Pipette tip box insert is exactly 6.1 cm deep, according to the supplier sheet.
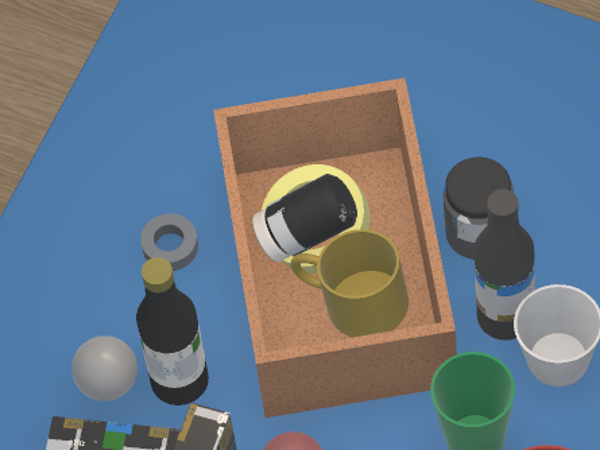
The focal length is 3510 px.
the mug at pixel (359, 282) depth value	360 cm.
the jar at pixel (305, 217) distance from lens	356 cm.
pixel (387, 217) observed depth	368 cm.
